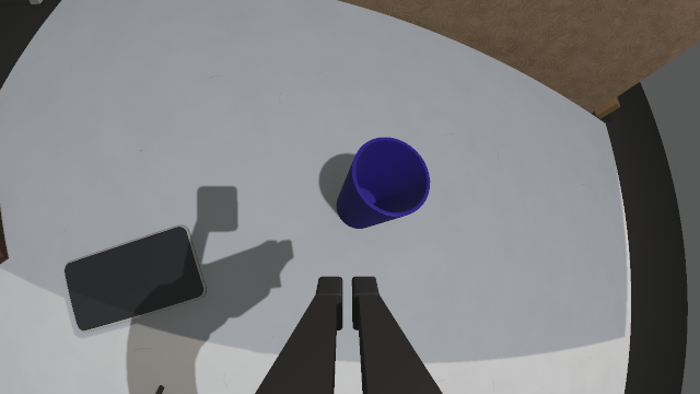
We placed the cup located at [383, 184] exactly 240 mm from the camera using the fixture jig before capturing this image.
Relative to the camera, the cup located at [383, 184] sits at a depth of 240 mm.
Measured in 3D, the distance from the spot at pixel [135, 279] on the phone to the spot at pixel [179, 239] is 47 mm.
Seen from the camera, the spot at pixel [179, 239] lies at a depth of 203 mm.
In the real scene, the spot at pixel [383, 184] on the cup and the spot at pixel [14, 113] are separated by 382 mm, point to point.
